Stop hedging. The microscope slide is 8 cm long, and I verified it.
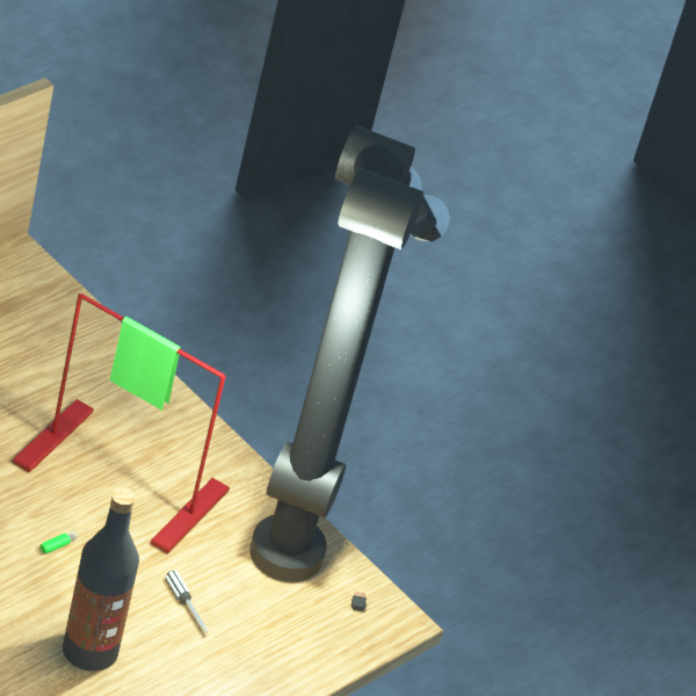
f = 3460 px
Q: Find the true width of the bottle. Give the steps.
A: Distance from the camera: about 451.7 cm
Edge pixels: (78, 573), (134, 585)
Size in pixels = sqrt((134 - 78)^2 + (585 - 573)^2) = 57 px
Actual size = distance from the camera * size in pixels / focal length = 451.7 * 57 / 3460 = 7.4 cm
